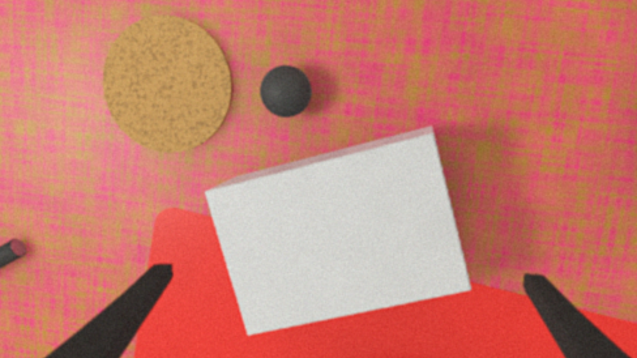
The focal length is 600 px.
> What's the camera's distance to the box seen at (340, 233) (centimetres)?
about 33.2 centimeters
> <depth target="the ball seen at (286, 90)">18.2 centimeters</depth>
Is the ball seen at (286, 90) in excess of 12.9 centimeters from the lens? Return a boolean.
true
